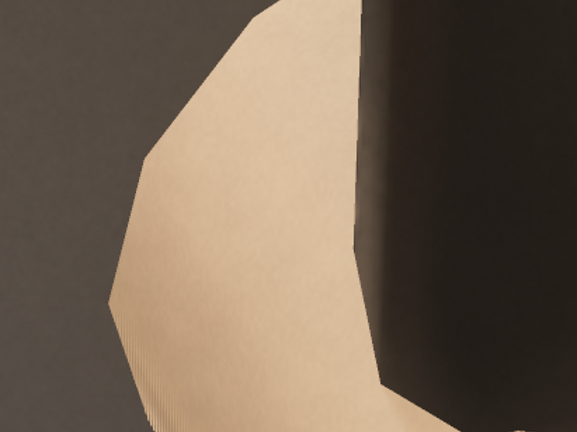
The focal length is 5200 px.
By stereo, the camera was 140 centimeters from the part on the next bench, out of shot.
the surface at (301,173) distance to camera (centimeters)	46.1
